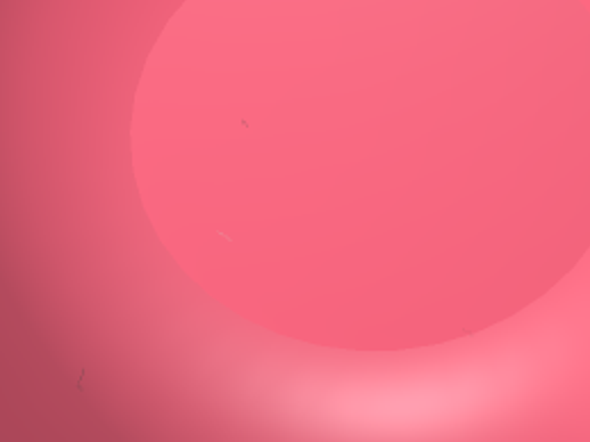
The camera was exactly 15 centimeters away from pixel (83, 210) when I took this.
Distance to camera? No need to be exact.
15 centimeters.

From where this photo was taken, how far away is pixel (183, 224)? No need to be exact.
Roughly 15 centimeters.

